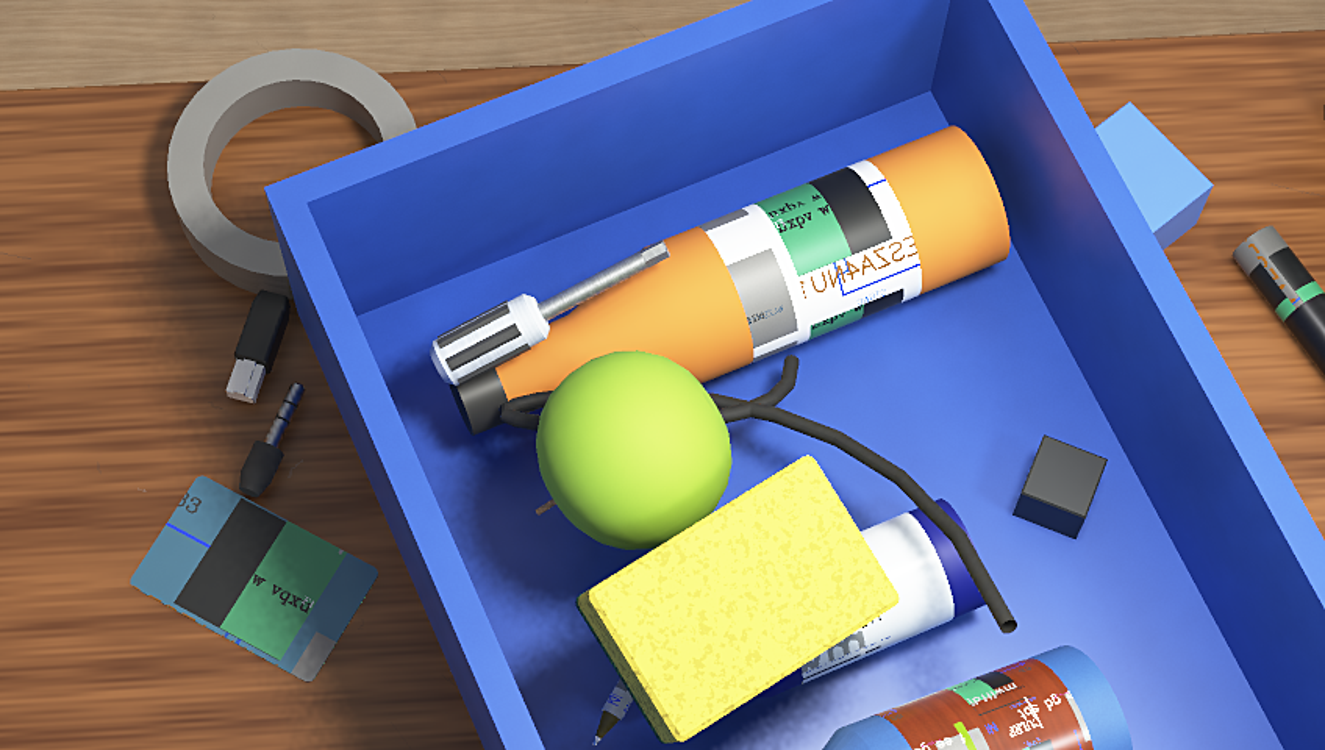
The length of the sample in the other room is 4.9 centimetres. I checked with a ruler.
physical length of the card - 8.6 centimetres.
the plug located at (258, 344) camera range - 114.2 centimetres.
